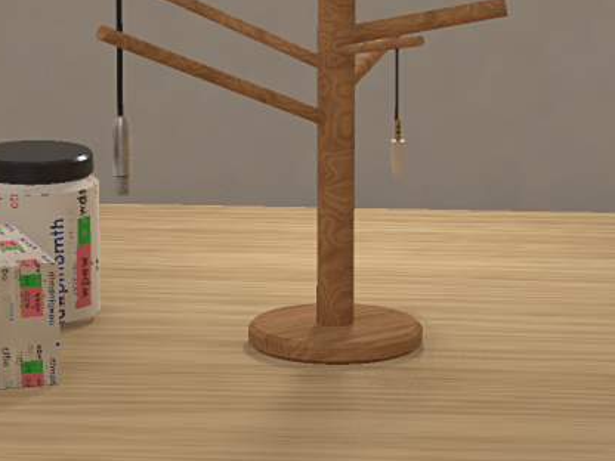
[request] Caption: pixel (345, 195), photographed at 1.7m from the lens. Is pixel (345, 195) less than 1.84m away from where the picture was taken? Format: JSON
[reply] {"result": true}
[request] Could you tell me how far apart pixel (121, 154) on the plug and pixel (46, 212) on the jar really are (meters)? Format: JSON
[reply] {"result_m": 0.06}
